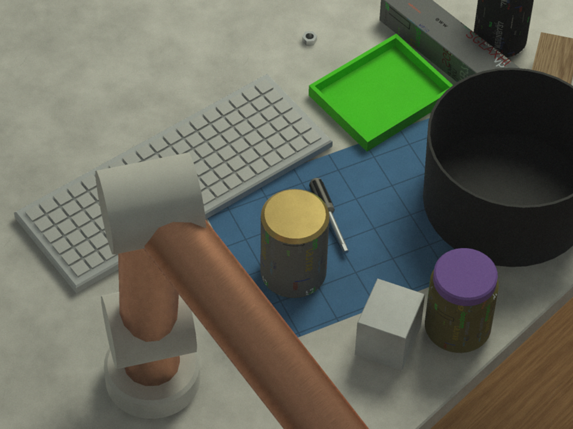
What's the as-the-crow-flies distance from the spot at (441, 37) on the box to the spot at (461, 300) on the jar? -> 1.4 feet.
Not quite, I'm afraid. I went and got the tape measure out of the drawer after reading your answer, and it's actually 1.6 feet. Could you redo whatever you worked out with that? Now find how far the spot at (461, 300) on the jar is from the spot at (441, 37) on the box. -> 1.6 feet.
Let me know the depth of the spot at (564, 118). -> 8.4 feet.
